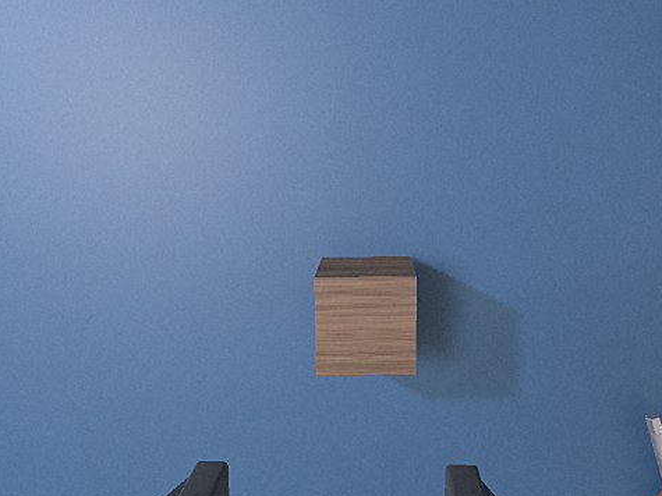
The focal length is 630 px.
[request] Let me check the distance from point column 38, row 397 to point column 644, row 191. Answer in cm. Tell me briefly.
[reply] My estimate is 38cm.
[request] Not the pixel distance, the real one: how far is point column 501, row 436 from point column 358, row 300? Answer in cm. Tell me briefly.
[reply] Around 14.2cm, point to point.
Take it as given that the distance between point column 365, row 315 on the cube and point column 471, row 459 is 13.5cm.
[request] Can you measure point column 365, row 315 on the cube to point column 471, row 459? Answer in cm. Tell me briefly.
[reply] It's 13.5cm, as stated.
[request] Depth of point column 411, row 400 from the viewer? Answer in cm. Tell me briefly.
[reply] That's 38.4cm.
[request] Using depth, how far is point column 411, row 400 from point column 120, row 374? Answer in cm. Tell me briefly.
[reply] 17.6cm
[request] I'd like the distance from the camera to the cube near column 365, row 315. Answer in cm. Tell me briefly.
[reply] The depth is 32.3cm.
